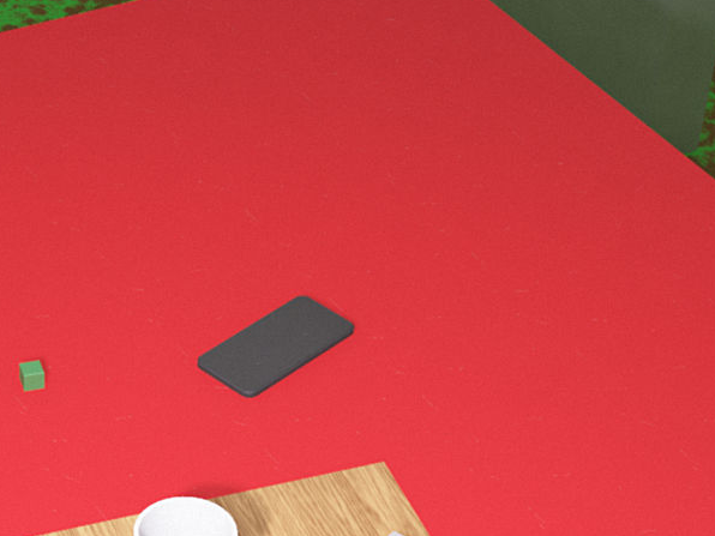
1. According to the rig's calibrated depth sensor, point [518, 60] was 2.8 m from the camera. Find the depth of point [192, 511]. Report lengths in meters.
1.96
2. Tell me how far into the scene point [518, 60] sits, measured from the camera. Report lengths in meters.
2.8
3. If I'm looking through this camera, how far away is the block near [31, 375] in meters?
2.2
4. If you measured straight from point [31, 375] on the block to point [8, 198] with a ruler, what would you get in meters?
0.34
